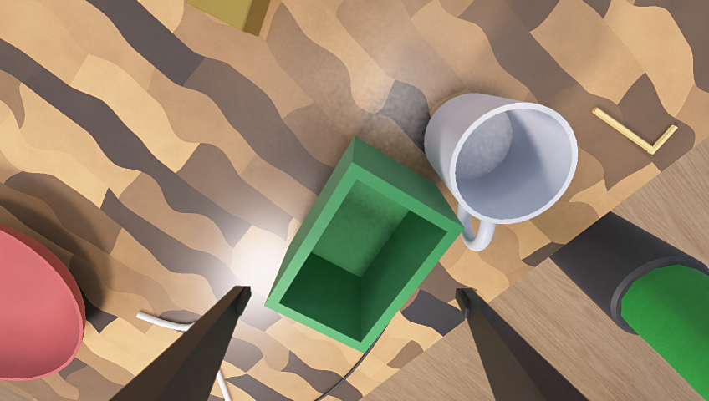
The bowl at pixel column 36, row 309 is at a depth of 34.4 cm.
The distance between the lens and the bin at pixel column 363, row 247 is 31.2 cm.
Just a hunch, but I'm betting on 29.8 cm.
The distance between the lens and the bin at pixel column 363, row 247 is 31.2 cm.
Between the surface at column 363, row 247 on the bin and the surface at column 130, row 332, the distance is 27.1 cm.
